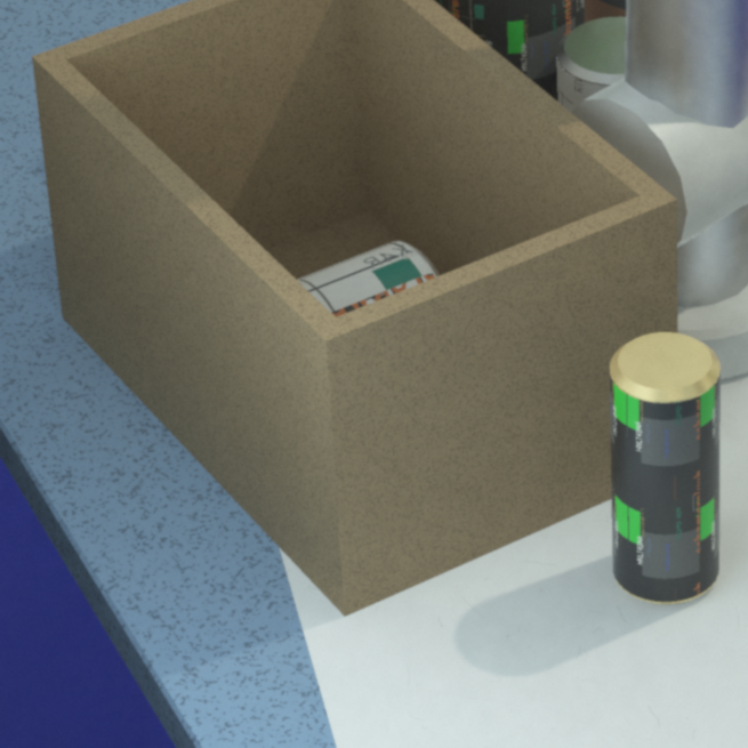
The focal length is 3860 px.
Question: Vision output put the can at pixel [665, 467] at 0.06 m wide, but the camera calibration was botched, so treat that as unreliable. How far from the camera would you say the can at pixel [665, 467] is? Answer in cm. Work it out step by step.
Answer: Real size: about 5.2 cm
Edge pixels: (611, 468), (720, 468)
Size in pixels = 720 - 611 = 109 px
Depth = focal length * real size / size in pixels = 3860 * 5.2 / 109 = 184.1 cm
